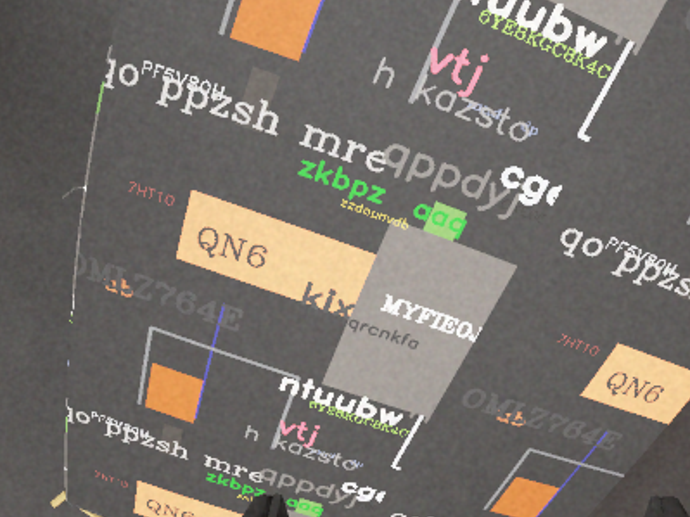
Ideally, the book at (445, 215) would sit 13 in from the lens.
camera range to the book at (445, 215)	5.6 in
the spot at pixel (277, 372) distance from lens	6.7 in
